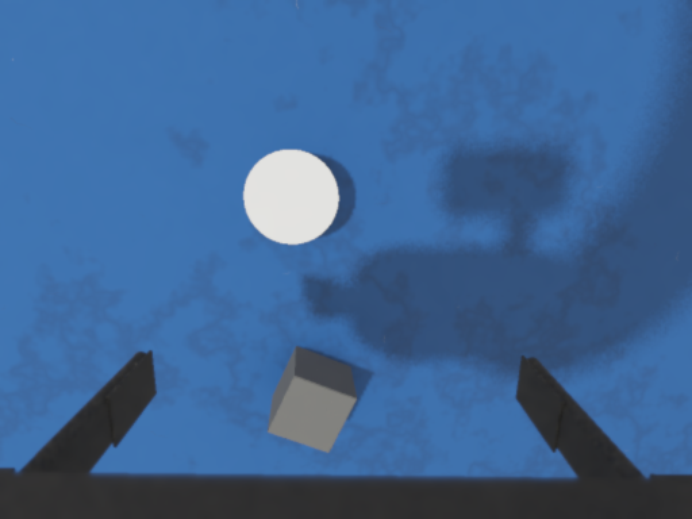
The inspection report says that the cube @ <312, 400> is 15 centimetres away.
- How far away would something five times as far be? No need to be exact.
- 75 centimetres
